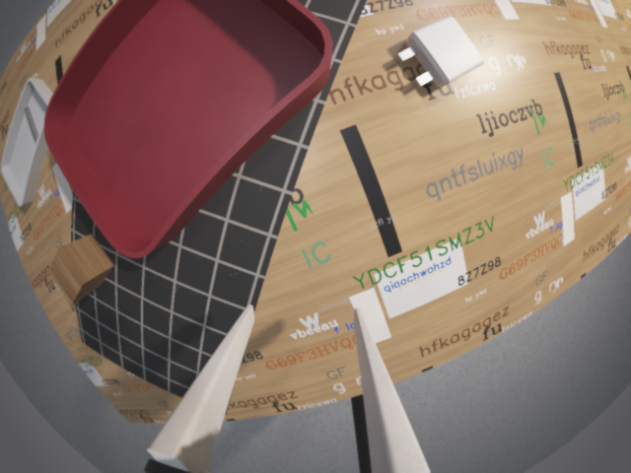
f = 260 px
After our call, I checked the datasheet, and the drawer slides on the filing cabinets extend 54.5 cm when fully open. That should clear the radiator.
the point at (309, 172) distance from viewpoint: 18.5 cm
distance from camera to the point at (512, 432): 127.4 cm
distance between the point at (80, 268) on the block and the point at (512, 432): 259.6 cm
